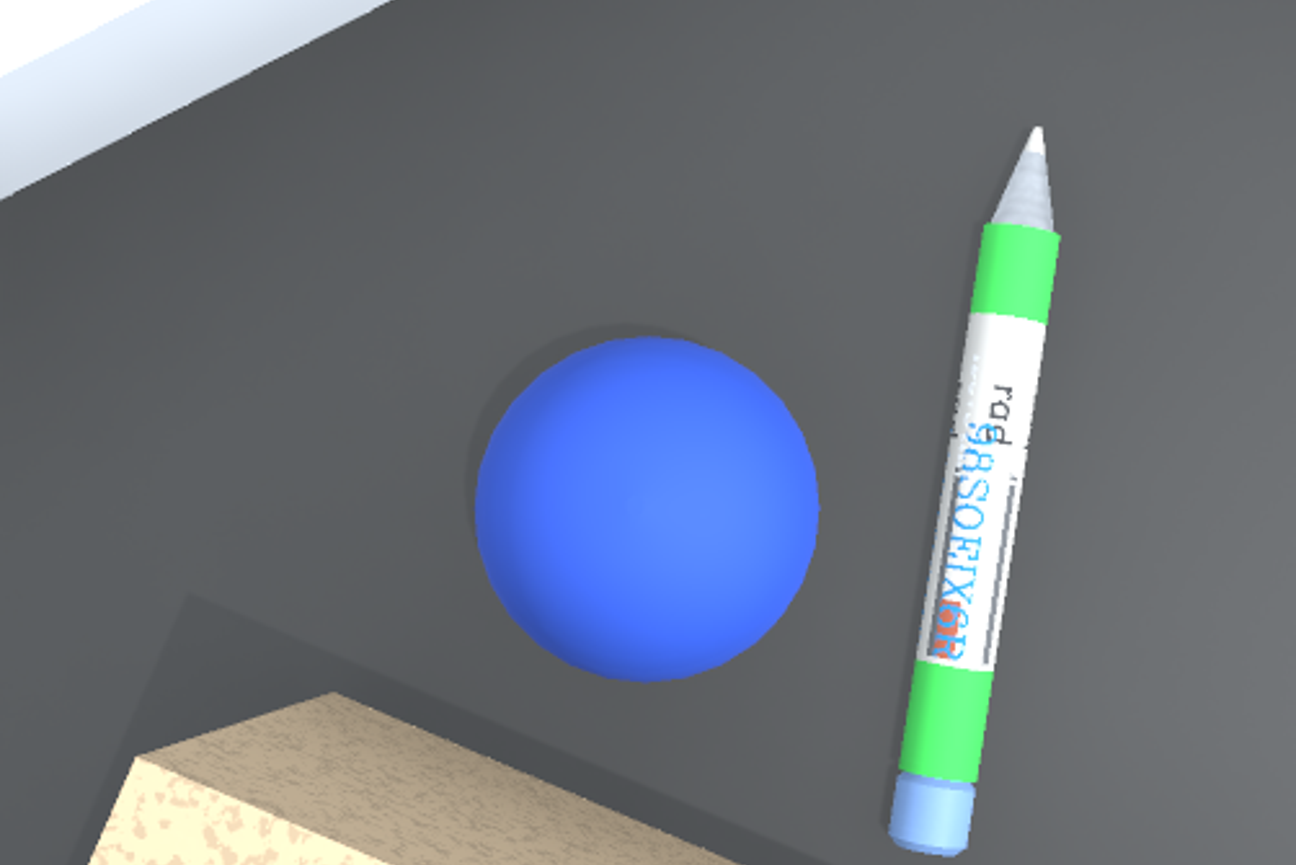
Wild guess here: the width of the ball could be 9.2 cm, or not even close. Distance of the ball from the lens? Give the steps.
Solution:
Actual size ~ 3.6 cm
Edge pixels: (525, 631), (768, 388)
Size in pixels = sqrt((768 - 525)**2 + (631 - 388)**2) = 344 px
Focal length ~ 2170 px
Distance = focal length * actual size / size in pixels = 2170 * 3.6 / 344 = 22.7 cm
